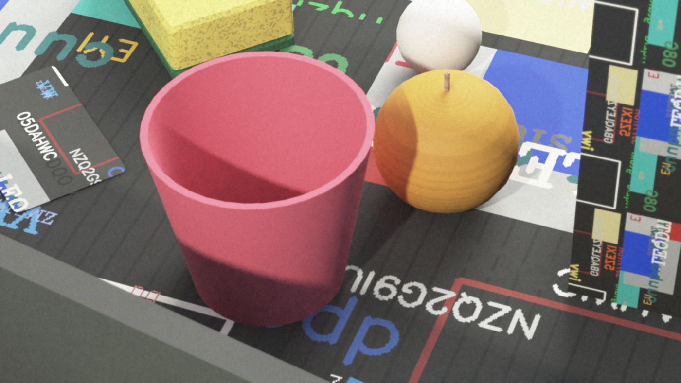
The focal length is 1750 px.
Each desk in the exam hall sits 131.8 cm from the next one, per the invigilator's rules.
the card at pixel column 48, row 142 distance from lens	80.3 cm.
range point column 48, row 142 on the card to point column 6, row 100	3.8 cm.
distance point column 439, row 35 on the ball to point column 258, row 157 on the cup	11.3 cm.
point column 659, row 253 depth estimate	69.4 cm.
